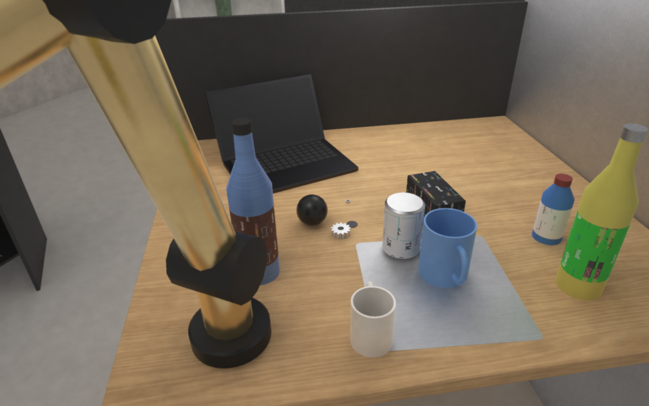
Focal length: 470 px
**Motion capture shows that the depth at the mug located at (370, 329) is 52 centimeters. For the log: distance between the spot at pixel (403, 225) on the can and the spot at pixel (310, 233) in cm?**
about 16.7 cm

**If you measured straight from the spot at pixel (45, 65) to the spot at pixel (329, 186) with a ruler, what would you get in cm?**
about 278.4 cm

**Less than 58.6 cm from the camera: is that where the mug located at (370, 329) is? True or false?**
true

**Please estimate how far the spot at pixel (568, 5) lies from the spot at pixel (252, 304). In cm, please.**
about 80.6 cm

